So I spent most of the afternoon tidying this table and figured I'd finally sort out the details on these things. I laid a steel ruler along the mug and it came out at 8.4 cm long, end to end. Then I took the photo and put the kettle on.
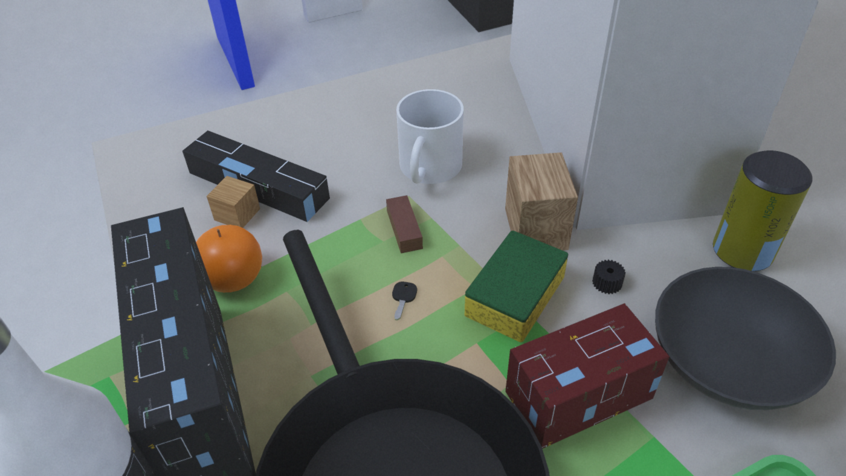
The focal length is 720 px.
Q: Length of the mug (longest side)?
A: 8.4 cm
